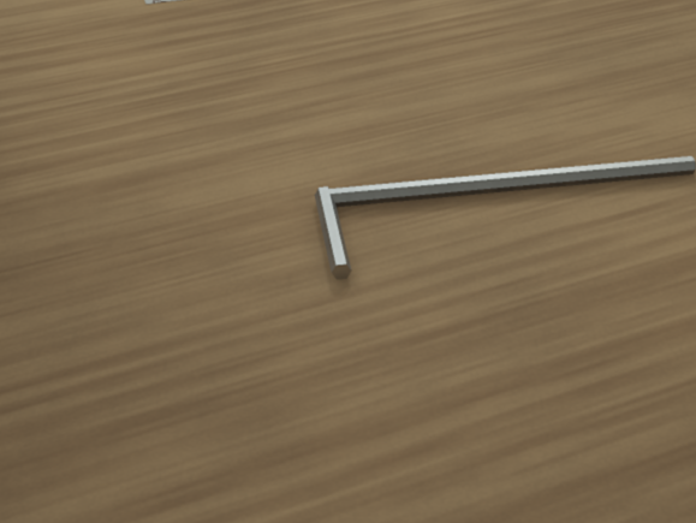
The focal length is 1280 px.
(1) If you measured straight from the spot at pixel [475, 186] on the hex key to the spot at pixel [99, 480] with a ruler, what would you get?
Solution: Around 11 centimeters.
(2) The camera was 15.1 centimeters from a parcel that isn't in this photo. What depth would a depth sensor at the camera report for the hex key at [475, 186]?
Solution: Around 27.7 centimeters.
